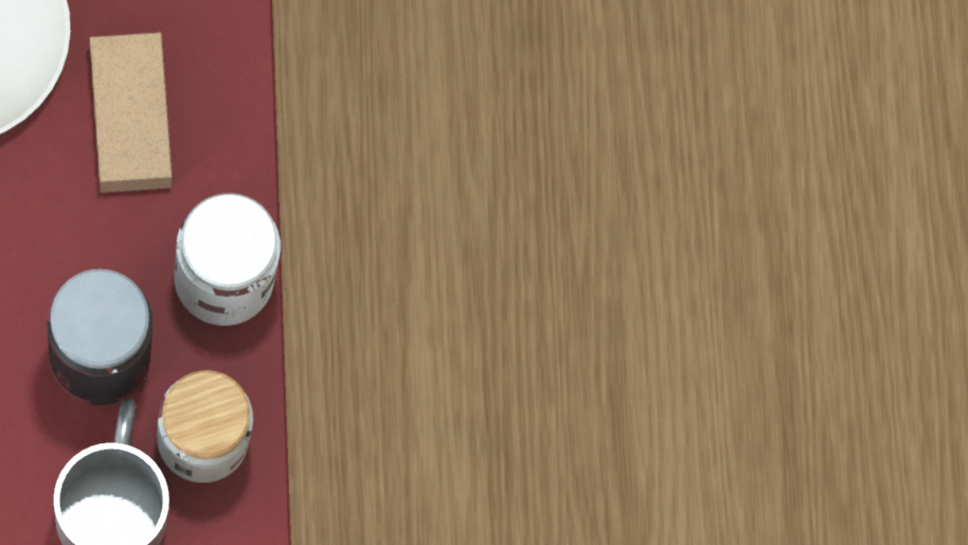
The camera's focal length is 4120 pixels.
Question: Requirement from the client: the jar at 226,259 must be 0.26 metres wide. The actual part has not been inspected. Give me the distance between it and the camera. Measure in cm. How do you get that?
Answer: Actual size: about 6.5 cm
Endpoints: (176, 250), (276, 267)
Apparent size = sqrt((276 - 176)^2 + (267 - 250)^2) = 101 px
Distance from the camera = focal length * actual size / apparent size = 4120 * 6.5 / 101 = 265.1 cm
